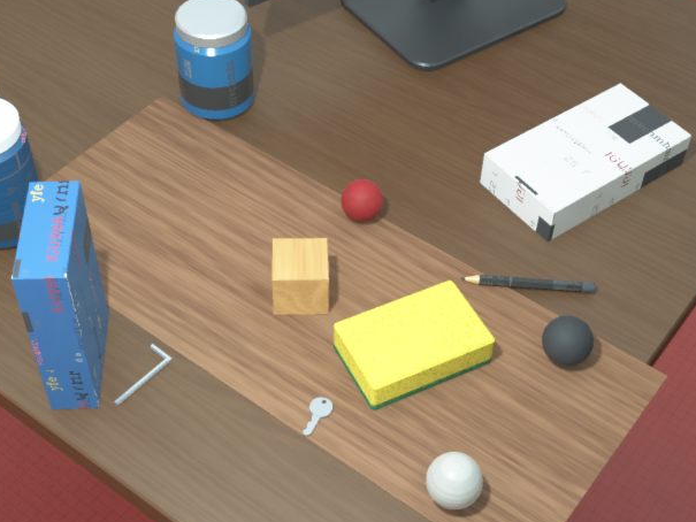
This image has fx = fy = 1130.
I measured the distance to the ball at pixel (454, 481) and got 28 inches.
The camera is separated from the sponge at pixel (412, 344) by 31.1 inches.
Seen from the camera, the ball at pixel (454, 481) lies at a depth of 28 inches.
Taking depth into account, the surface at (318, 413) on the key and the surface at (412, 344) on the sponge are 3.2 inches apart.
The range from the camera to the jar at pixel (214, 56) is 36.5 inches.
